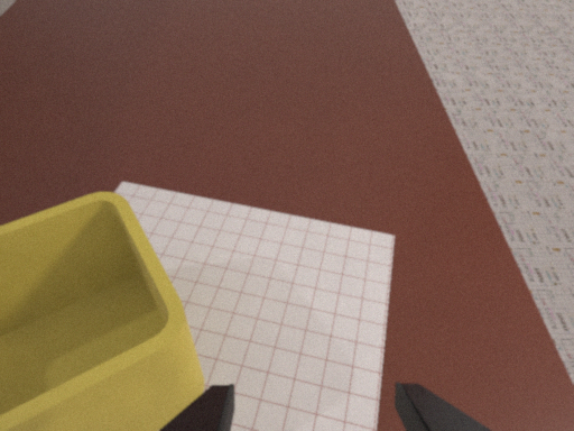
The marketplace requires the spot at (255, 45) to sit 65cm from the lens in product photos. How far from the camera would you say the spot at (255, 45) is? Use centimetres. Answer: ~52.7cm
